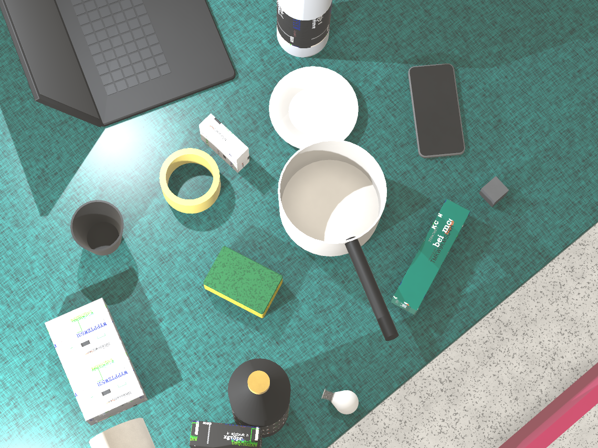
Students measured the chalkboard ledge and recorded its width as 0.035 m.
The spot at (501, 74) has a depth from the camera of 2.3 m.
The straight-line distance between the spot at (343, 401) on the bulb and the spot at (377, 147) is 0.4 m.
